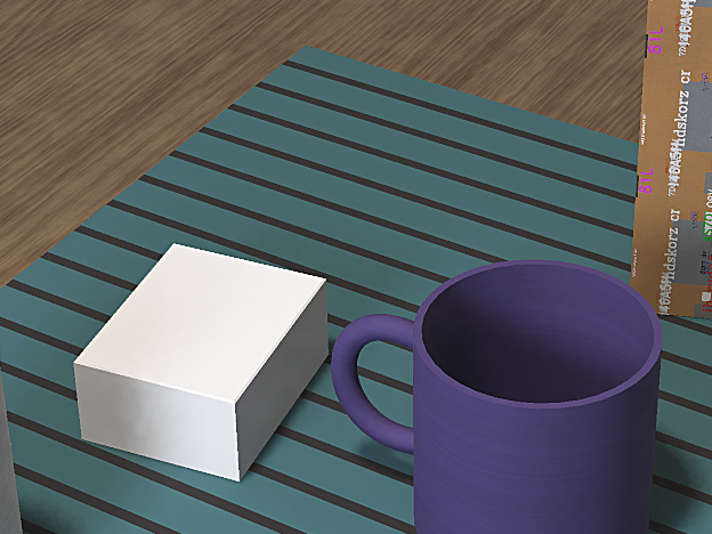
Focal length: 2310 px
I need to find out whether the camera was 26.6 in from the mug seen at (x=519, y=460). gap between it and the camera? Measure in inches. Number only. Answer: 31.4
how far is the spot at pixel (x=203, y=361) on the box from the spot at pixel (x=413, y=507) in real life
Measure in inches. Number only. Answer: 3.9
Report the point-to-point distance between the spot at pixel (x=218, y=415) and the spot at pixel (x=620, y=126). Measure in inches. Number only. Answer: 76.7
